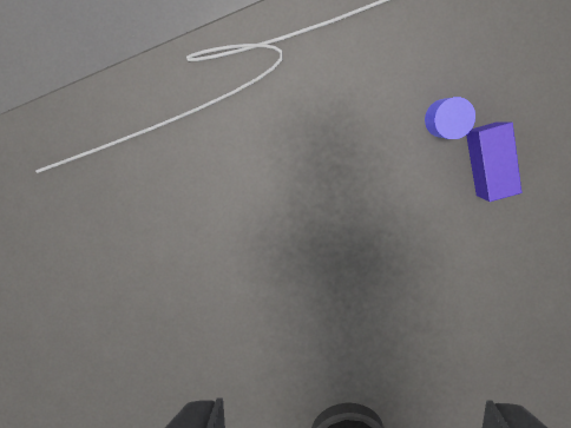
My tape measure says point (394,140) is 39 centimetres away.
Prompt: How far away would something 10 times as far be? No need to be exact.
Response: 390 centimetres

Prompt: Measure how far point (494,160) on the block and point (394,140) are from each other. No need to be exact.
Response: 9 centimetres

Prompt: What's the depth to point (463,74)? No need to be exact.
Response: 37 centimetres

